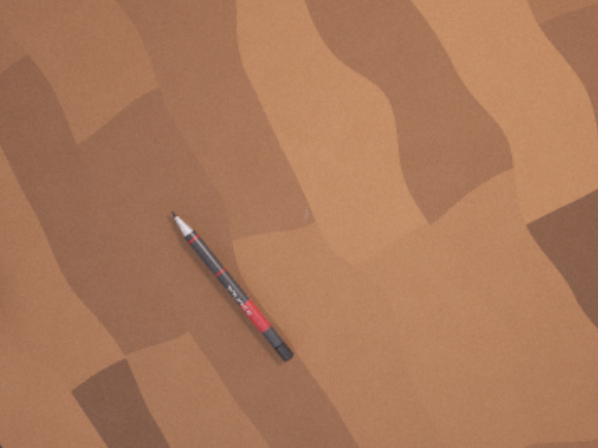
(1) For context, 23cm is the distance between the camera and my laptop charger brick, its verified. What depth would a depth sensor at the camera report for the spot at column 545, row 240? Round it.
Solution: 37cm
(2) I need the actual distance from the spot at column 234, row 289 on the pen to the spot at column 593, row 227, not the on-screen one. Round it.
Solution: 25cm
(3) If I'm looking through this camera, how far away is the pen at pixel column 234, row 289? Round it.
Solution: 35cm
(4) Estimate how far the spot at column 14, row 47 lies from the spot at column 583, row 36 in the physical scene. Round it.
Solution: 37cm
